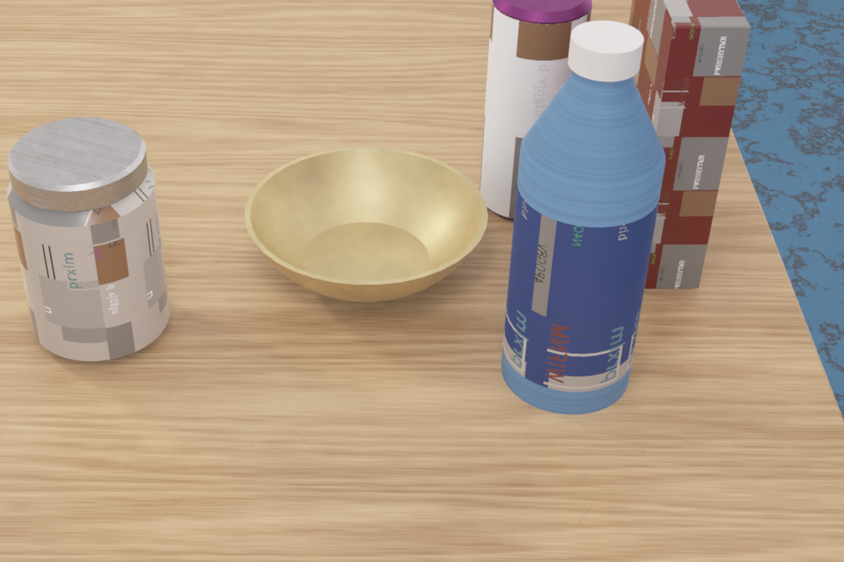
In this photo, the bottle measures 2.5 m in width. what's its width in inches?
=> 2.5 m can't be right. It looks like about 2.5 inches.
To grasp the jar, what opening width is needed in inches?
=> 2.7 inches
